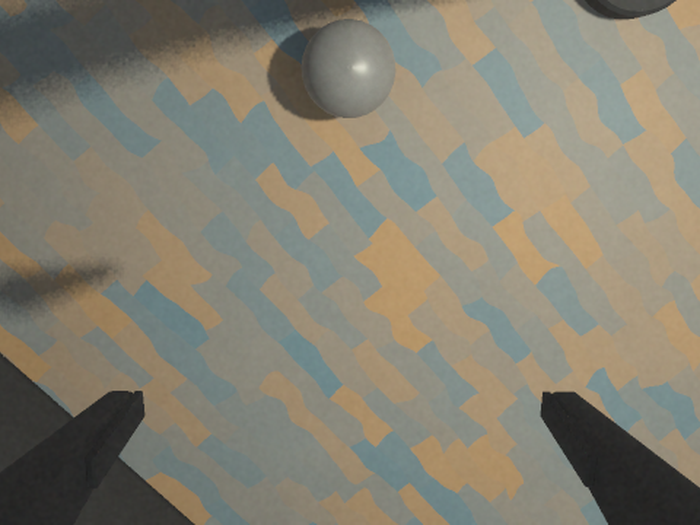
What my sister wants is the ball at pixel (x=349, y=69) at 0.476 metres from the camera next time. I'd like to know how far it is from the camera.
0.373 metres
